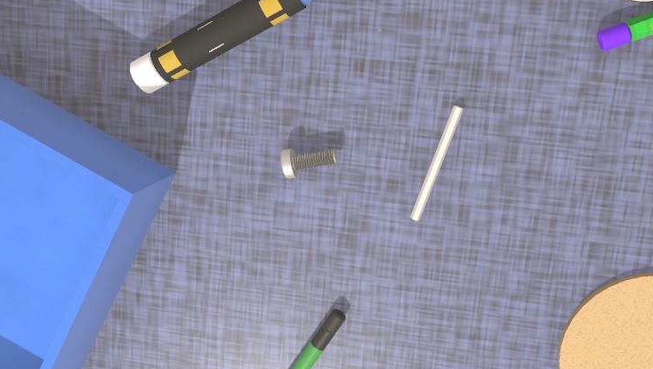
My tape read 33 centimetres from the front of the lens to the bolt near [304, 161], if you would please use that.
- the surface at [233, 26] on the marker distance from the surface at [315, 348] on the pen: 17.6 centimetres
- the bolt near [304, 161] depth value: 33 centimetres
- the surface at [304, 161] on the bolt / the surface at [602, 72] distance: 15.3 centimetres
